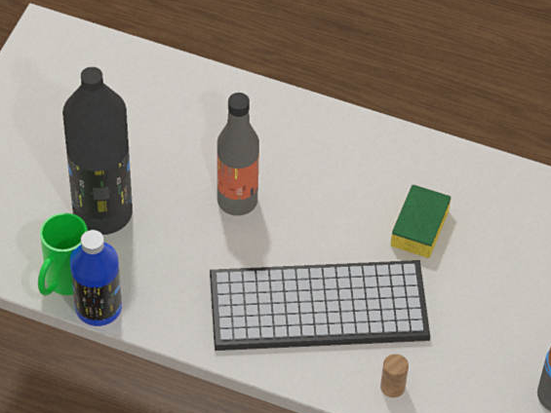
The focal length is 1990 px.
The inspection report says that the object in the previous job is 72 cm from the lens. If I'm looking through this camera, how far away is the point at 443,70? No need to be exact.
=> 402 cm
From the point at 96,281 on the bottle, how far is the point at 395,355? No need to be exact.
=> 42 cm
